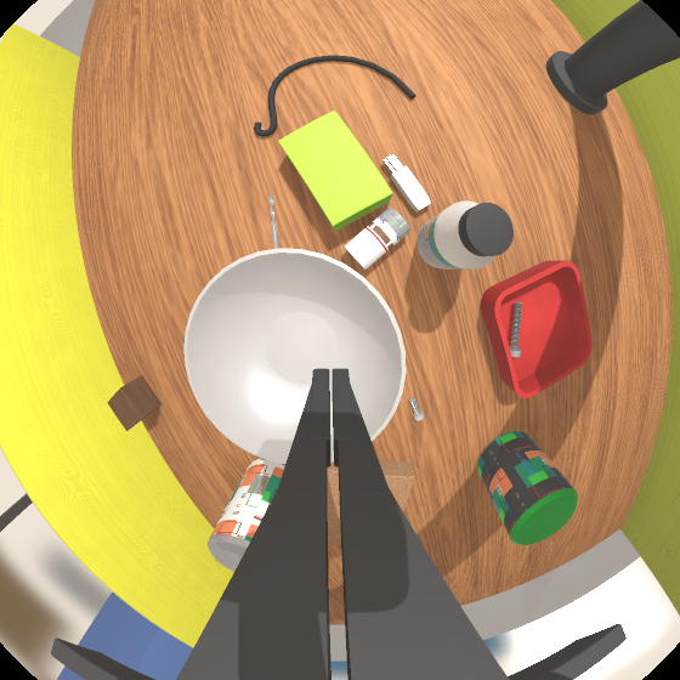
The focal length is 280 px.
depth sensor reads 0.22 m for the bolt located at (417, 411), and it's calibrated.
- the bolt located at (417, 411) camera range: 0.22 m
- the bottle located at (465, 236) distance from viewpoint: 0.12 m
